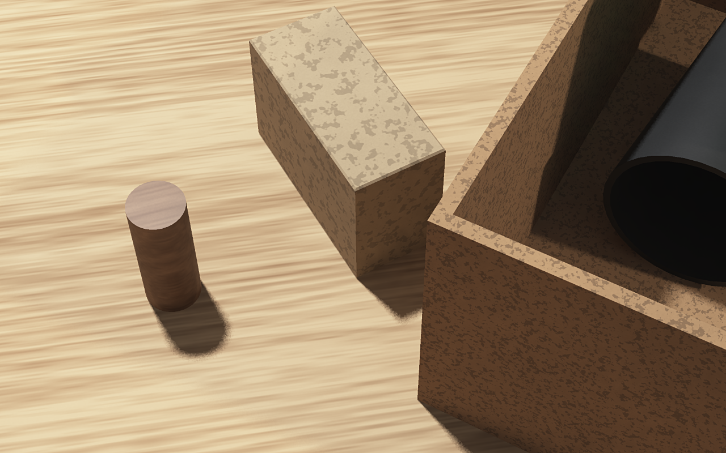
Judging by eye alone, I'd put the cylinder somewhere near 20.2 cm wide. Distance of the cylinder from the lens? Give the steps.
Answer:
Real span ≈ 2.2 cm
Opposite edges: (135, 252), (193, 240)
Apparent span = √((193 - 135)² + (252 - 240)²) = 59 px
Focal length ≈ 1370 px
Depth = focal length × real span / apparent span = 1370 × 2.2 / 59 = 51.1 cm
